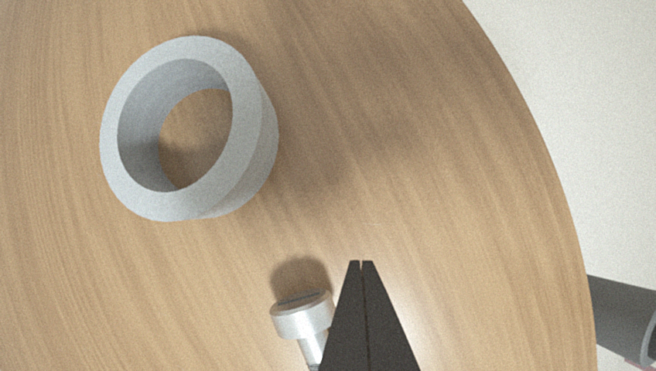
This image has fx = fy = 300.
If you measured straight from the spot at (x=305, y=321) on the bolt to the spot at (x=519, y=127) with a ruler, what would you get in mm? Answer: 197
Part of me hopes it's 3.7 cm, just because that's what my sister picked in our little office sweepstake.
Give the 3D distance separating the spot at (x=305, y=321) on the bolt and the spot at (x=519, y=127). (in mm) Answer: 197
